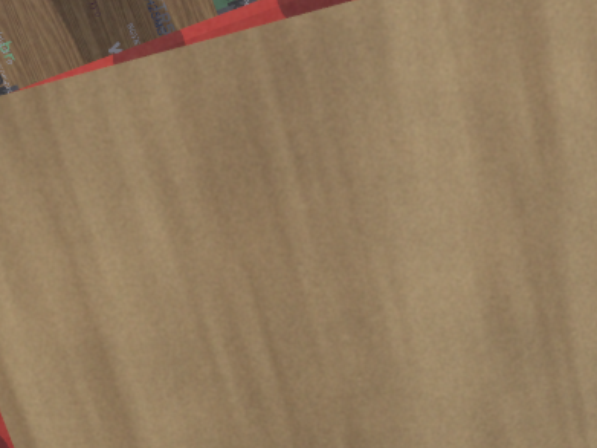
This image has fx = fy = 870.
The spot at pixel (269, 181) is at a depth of 15.9 cm.
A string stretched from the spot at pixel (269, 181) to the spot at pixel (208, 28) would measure 2.9 cm.
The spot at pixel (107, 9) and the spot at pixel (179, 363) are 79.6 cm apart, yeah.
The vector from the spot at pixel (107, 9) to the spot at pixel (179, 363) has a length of 79.6 cm.
